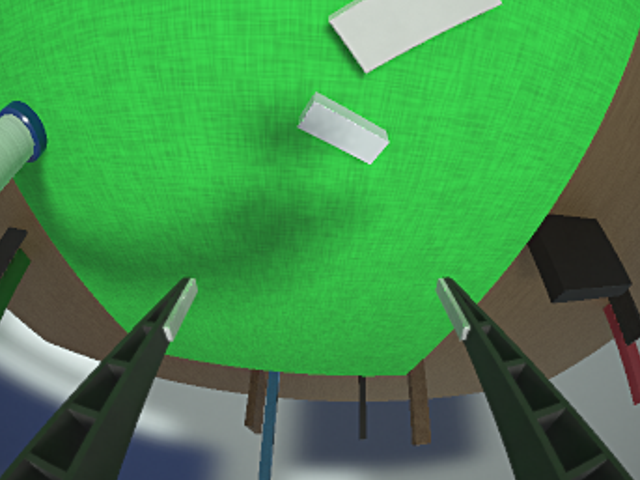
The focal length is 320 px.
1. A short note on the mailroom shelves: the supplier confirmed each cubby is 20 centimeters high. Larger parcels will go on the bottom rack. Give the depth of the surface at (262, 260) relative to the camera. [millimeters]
461 millimetres
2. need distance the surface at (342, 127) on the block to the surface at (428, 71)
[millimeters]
95 millimetres
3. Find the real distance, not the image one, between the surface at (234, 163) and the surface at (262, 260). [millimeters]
175 millimetres
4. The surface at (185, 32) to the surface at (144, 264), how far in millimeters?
400 millimetres
